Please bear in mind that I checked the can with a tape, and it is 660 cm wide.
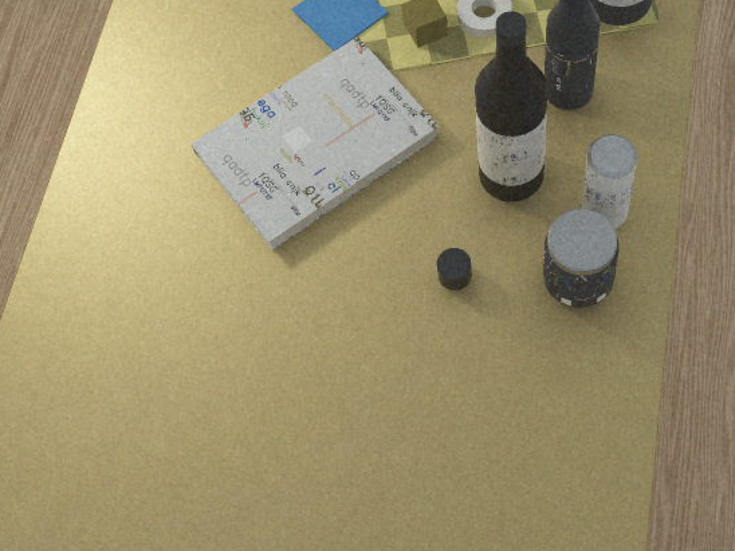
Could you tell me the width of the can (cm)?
Roughly 5 cm. The 660 cm figure must have the wrong number or unit.

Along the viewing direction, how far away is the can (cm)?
139 cm

